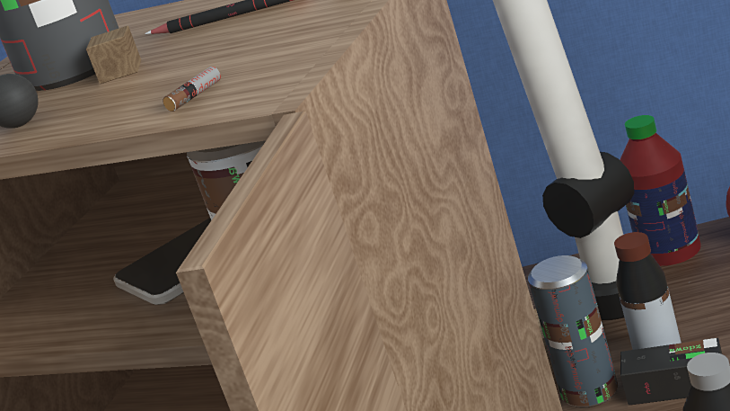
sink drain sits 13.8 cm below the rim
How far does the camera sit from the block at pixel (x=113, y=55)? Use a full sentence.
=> Relative to the camera, the block at pixel (x=113, y=55) sits at a depth of 88.2 cm.
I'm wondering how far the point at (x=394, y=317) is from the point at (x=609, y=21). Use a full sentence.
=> As the crow flies, the point at (x=609, y=21) to the point at (x=394, y=317) is 95.2 cm.
